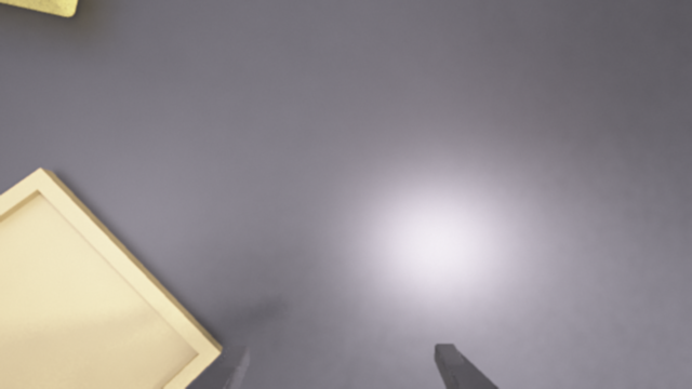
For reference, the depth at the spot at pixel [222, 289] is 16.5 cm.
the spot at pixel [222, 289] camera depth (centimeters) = 16.5
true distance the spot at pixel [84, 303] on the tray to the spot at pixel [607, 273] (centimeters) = 27.8
